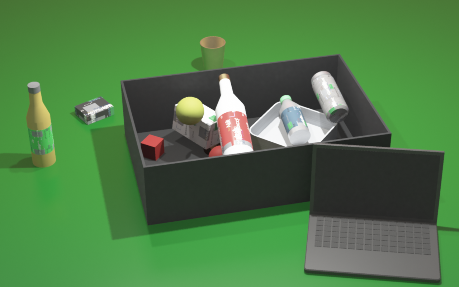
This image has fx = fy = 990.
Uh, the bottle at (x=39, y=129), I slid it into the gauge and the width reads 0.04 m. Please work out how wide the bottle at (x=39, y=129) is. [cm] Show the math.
Actual span = 4.0 cm, as given
No estimate is needed, so the answer is 4.0 cm.
